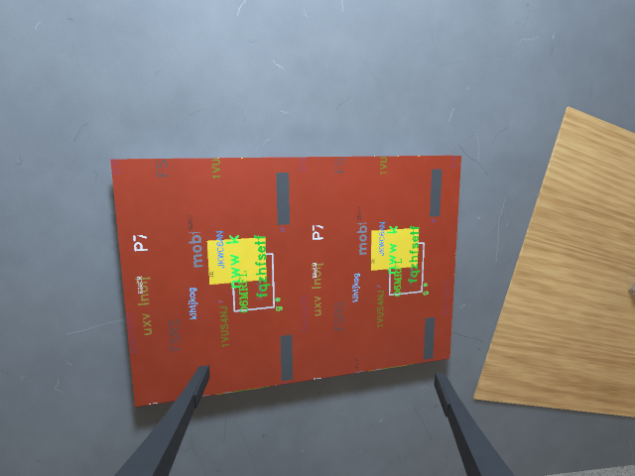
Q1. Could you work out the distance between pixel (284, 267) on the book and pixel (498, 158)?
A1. 18.7 cm

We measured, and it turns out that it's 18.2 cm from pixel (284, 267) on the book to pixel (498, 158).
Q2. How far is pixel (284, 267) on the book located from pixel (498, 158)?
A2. 18.2 cm

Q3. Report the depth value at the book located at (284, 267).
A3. 28.3 cm

